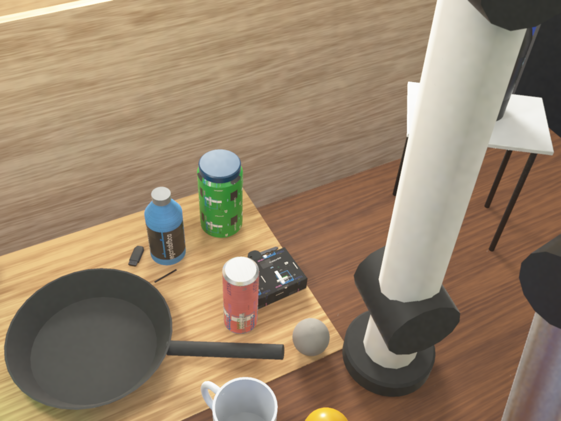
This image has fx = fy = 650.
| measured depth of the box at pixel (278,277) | 106.3 cm |
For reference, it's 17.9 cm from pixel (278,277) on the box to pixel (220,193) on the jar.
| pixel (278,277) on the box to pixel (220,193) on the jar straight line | 17.9 cm |
